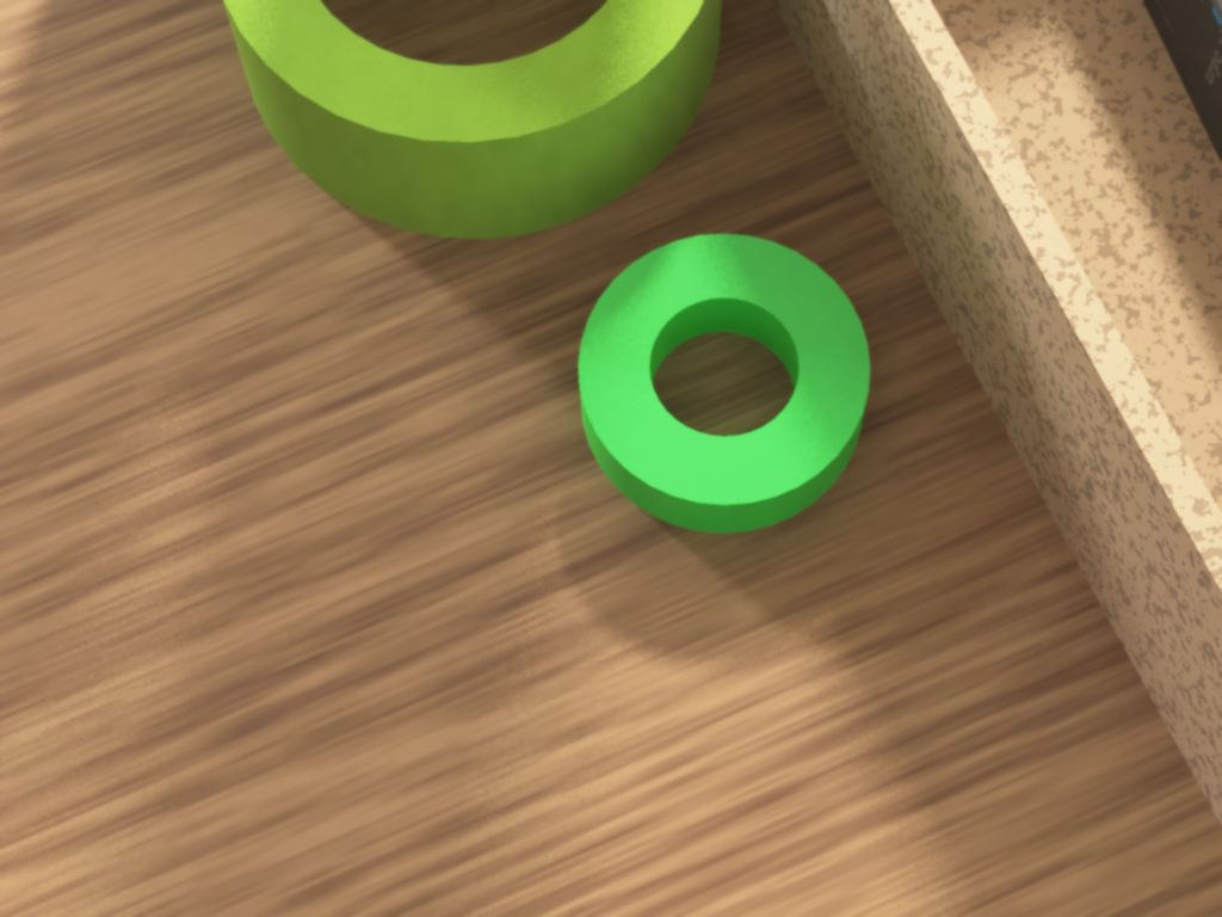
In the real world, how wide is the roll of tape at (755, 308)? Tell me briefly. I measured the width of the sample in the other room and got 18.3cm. The true width of the roll of tape at (755, 308) is 6.1cm.
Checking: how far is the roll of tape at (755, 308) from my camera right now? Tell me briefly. The roll of tape at (755, 308) is at a depth of 57.4cm.
